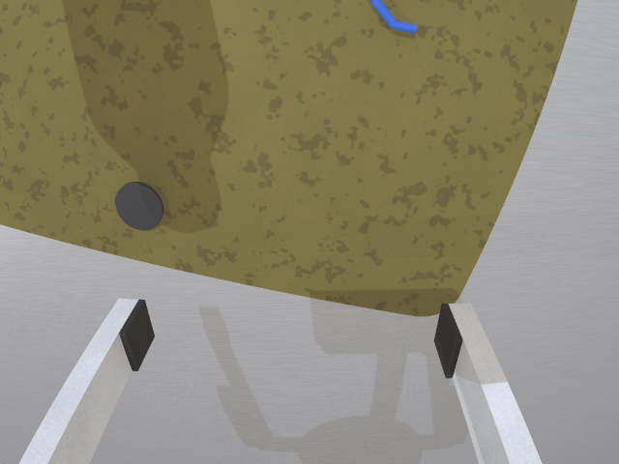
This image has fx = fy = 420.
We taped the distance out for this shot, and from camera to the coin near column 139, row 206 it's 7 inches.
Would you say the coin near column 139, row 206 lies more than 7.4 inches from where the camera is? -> No
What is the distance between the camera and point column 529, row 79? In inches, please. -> 5.6 inches
